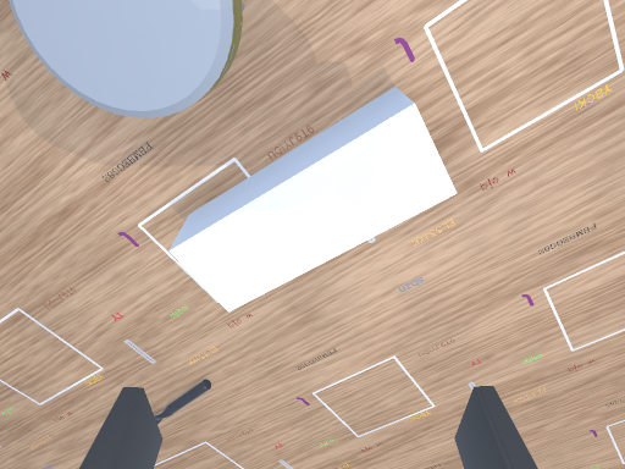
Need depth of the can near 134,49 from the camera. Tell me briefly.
Somewhere near 15.3 cm.
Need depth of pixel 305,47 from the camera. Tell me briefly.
18.5 cm or so.
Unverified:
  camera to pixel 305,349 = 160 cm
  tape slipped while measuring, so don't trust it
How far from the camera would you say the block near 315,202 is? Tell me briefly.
About 18.3 cm.
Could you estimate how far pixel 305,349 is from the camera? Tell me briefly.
Depth: 28.9 cm.
